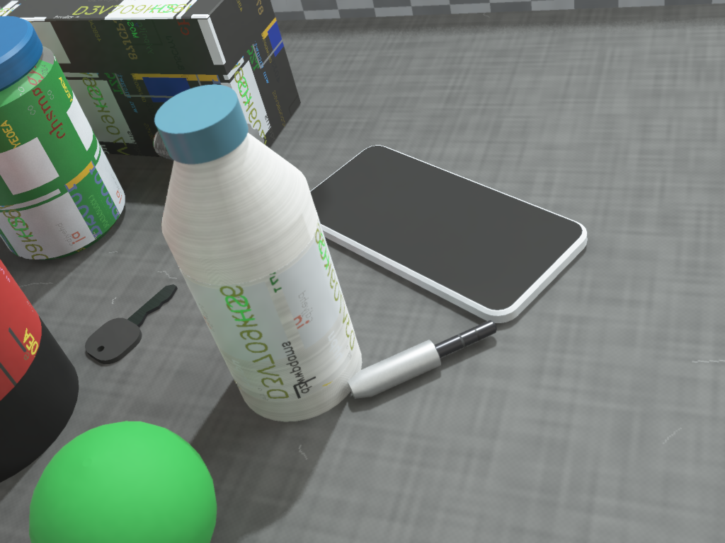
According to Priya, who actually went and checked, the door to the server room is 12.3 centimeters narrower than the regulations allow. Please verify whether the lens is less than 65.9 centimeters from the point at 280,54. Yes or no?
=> yes
